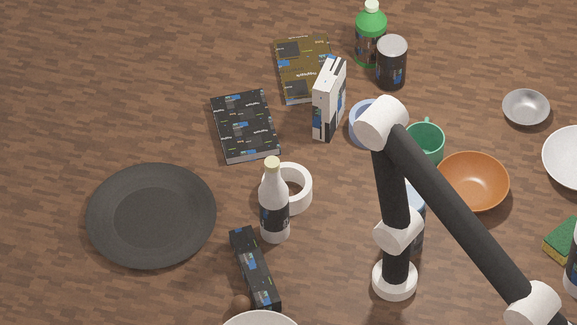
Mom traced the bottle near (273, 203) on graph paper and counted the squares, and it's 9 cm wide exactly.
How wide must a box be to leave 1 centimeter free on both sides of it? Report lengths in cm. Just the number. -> 11
